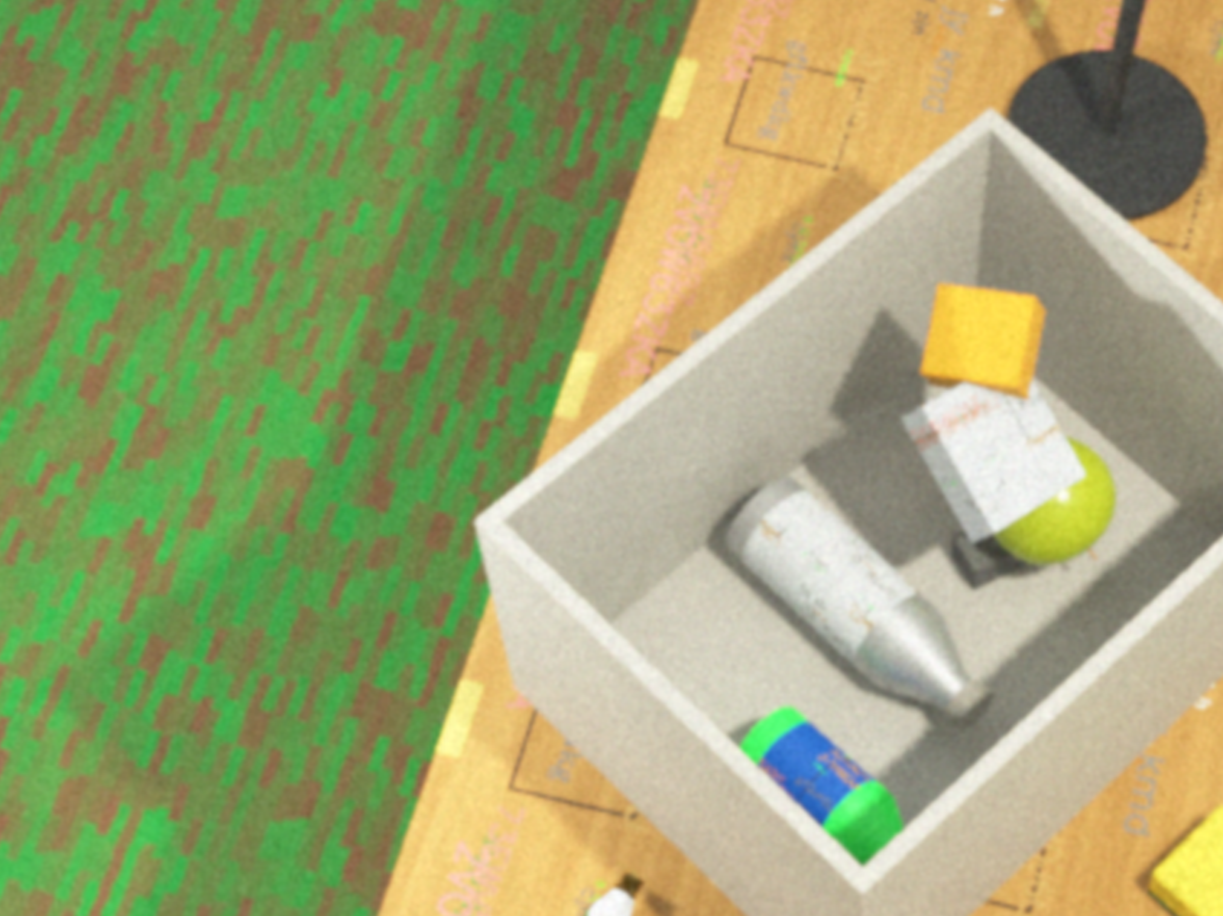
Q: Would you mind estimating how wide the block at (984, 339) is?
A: 0.06 meters
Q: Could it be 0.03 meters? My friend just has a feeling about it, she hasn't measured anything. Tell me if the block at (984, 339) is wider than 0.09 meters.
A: No
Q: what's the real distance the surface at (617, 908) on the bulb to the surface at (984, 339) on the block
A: 0.4 meters
